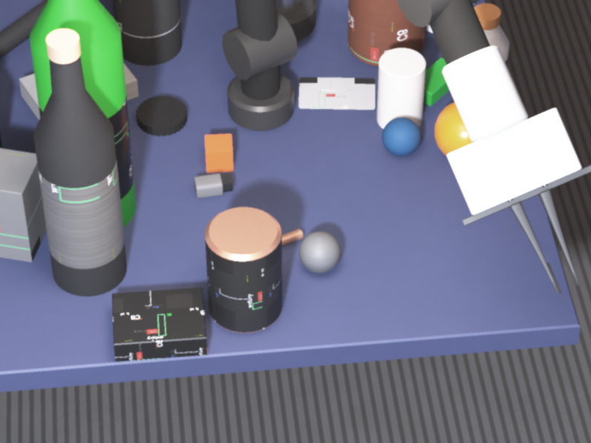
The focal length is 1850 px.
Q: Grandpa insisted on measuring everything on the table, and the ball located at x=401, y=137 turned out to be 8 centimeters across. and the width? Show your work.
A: True span = 8.0 cm (given)
Answer: 8.0 cm
